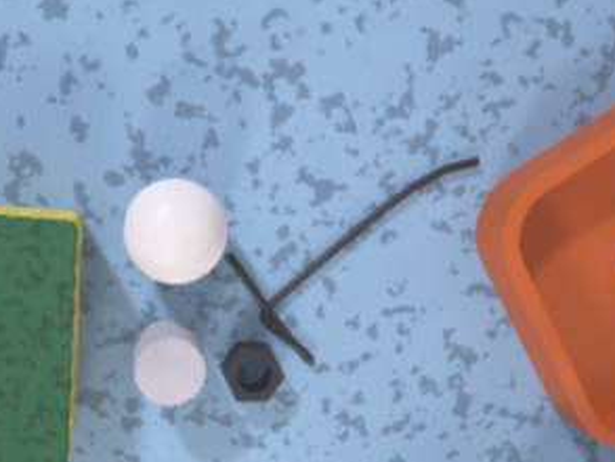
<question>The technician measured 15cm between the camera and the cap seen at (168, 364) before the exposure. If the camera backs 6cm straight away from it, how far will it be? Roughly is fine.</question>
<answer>21cm</answer>
